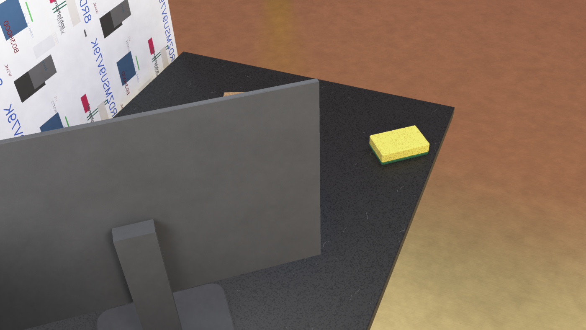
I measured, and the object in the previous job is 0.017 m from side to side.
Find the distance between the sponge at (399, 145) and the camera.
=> 1.32 m.
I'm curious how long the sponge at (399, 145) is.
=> 0.12 m.
